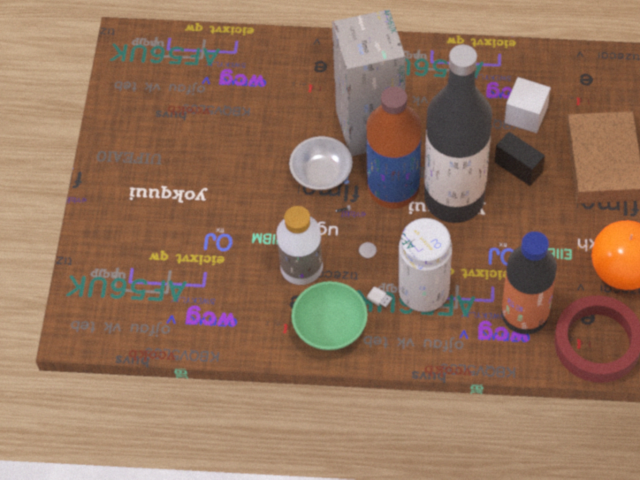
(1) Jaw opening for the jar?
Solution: Roughly 0.06m
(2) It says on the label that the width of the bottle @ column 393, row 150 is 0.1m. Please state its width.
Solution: 0.1m
